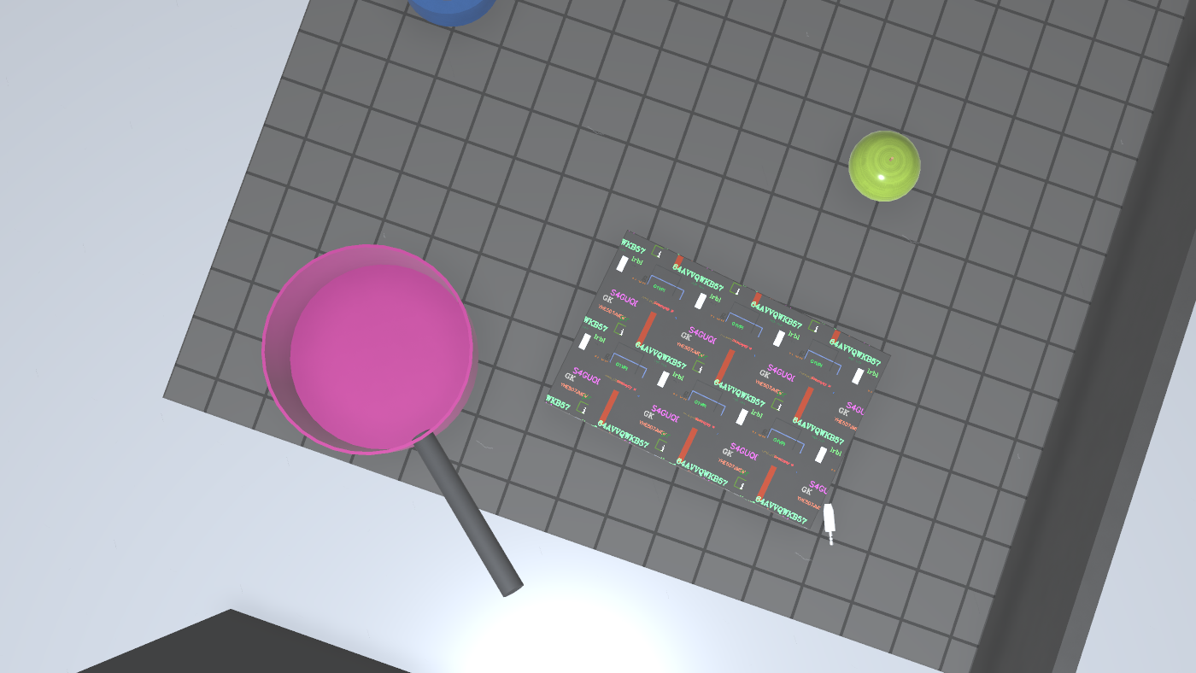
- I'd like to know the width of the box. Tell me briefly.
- Looks like 0.6 feet.
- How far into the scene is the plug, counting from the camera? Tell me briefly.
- About 5.3 feet from the camera.
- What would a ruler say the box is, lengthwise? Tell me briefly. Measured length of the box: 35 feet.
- That 35 feet doesn't fit this picture. I'd estimate 0.9 feet.
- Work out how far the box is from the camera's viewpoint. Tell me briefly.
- Roughly 5.2 feet.
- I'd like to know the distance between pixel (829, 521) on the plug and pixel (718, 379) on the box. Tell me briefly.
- My estimate is 0.6 feet.
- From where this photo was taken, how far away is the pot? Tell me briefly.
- Its depth is about 5.3 feet.
